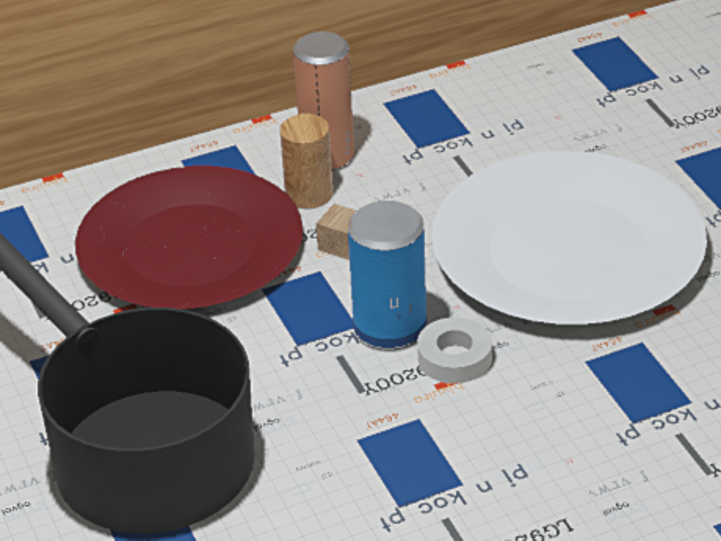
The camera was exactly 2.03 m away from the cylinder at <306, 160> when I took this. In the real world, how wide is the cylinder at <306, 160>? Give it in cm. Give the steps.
Depth = 203.0 cm (as stated)
Opposite edges: (282, 163), (330, 159)
Apparent span = √((330 − 282)² + (163 − 159)²) = 48 px
Focal length ≈ 2140 px
Real span = depth × apparent span ÷ focal length = 203.0 × 48 ÷ 2140 = 4.6 cm
